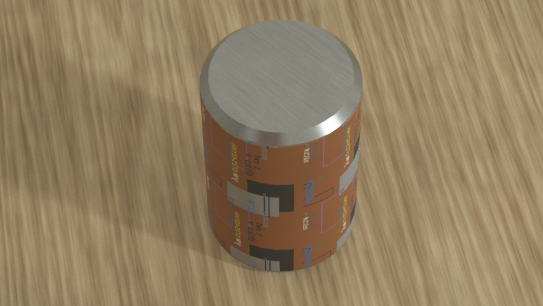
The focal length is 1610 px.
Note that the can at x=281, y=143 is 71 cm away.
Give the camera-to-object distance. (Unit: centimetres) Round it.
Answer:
71 cm
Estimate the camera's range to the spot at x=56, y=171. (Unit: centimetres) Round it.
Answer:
83 cm
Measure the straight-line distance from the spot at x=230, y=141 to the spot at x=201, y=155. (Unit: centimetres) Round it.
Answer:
12 cm
